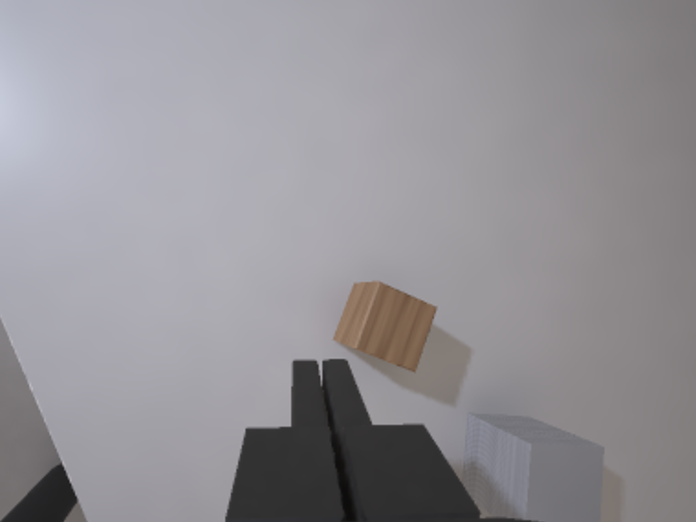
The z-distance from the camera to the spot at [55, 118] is 19 cm.
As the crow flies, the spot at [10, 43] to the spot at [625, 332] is 50 cm.
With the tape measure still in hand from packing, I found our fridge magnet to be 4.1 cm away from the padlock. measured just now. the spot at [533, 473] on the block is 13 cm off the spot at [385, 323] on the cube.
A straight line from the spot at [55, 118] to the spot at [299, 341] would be 21 cm long.
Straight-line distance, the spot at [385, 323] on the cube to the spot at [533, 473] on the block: 13 cm.
